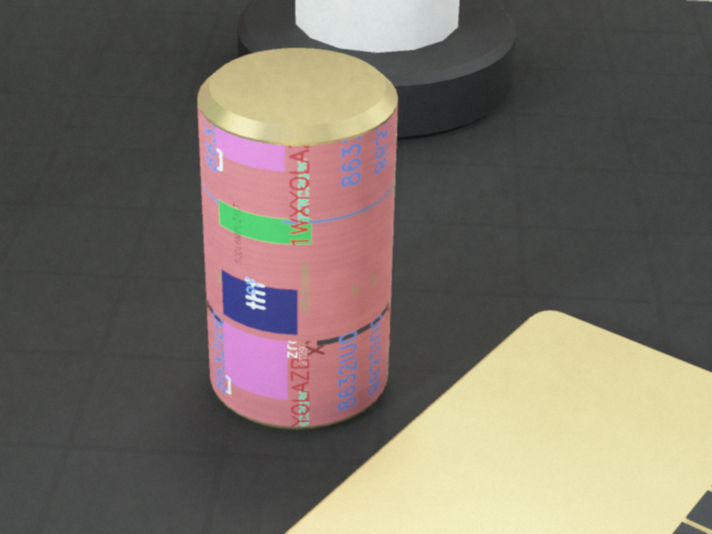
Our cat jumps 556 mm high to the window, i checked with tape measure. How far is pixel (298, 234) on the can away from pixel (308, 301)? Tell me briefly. About 26 mm, straight-line.
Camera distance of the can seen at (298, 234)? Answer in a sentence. I'd estimate 474 mm.
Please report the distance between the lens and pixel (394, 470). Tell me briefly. Depth: 488 mm.
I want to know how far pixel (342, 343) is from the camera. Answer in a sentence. It's about 503 mm away.
